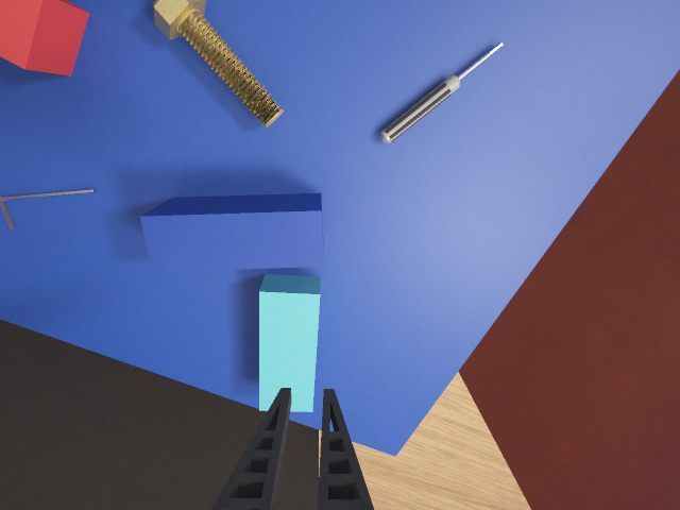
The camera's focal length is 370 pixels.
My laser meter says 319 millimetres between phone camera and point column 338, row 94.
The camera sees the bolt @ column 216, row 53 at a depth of 281 millimetres.
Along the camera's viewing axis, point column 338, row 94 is 319 millimetres out.
